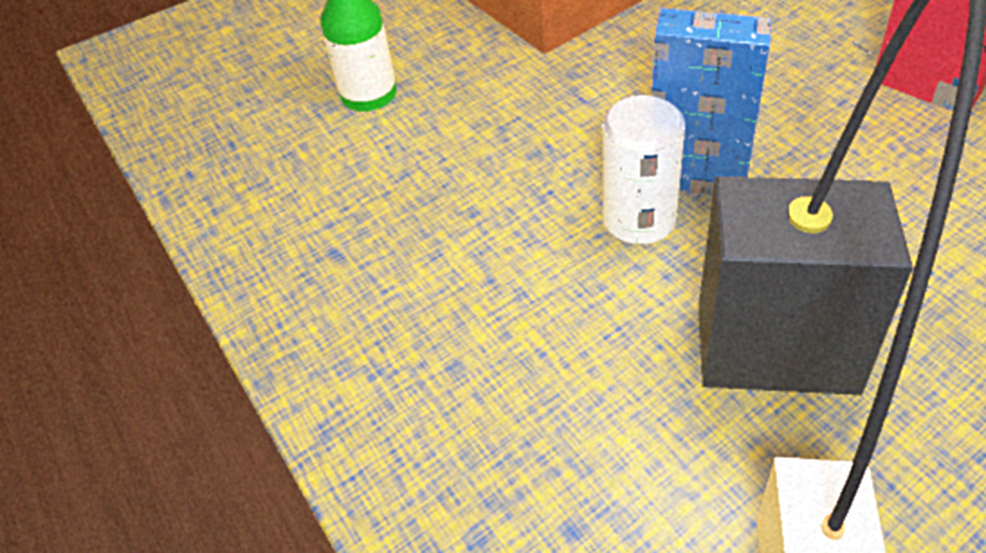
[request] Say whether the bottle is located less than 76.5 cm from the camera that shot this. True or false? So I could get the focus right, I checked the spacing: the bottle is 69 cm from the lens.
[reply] true
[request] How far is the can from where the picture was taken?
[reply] approx. 56.4 cm
